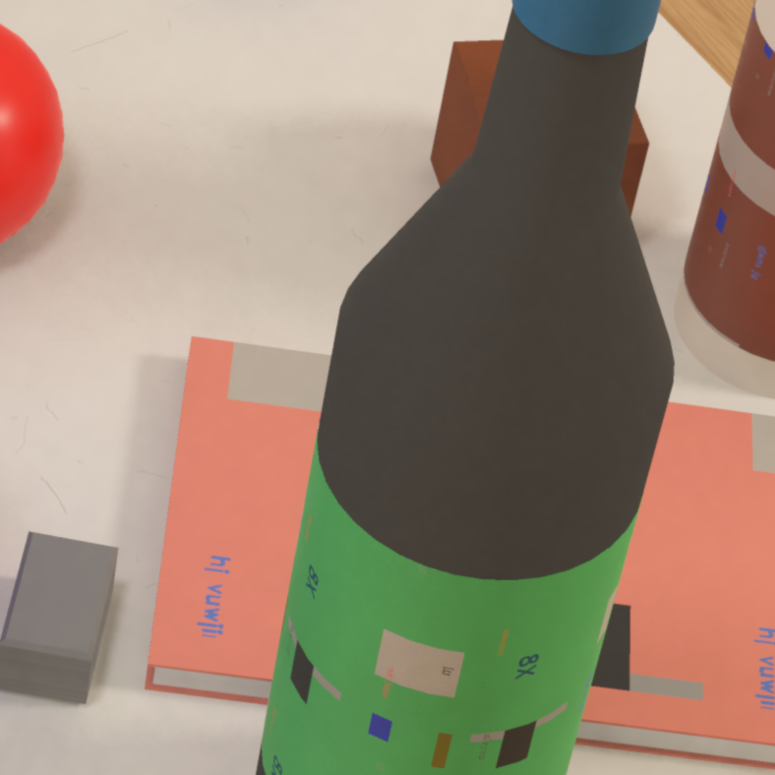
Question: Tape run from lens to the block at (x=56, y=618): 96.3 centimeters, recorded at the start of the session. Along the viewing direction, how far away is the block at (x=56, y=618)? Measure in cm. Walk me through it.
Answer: Depth = 96.3 cm, as given
There's nothing to calculate: the depth is 96.3 cm.
